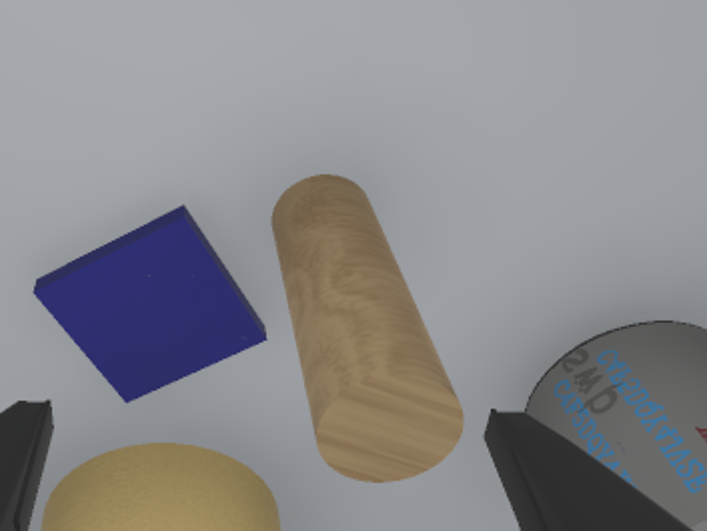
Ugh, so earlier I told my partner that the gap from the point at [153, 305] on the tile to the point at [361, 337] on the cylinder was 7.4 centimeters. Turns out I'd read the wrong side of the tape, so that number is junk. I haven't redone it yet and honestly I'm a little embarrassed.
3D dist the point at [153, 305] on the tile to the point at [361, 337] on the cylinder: 8 centimeters
